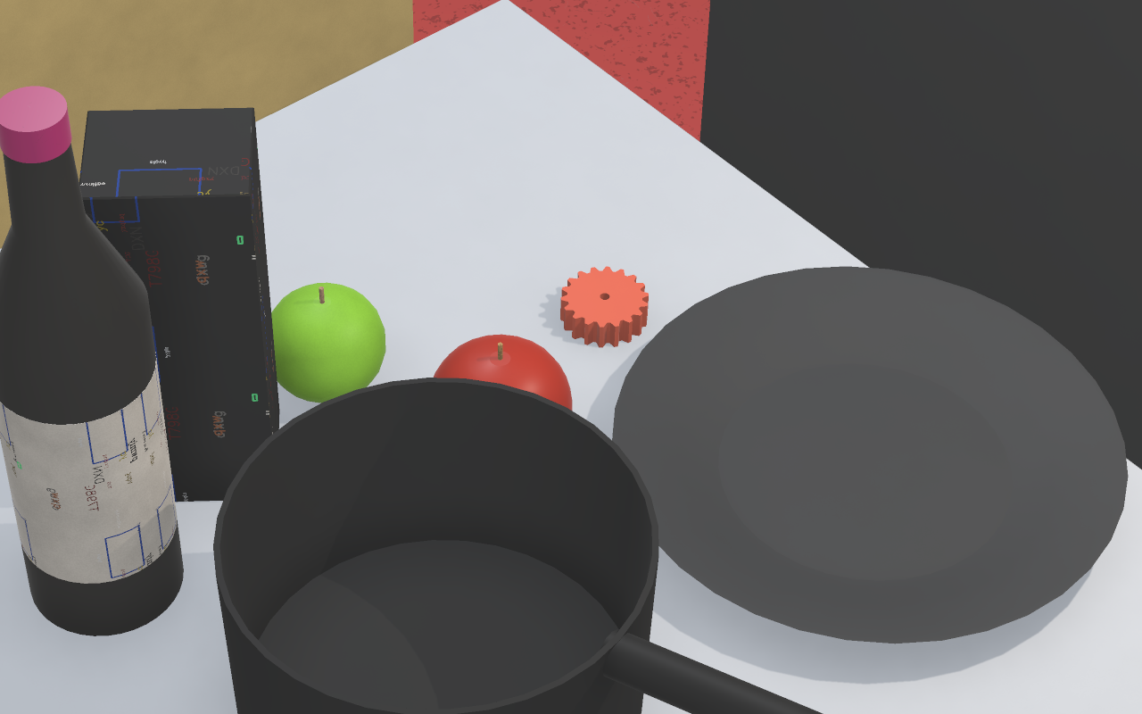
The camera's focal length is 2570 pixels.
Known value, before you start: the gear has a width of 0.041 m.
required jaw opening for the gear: 0.041 m
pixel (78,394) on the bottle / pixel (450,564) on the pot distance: 0.202 m
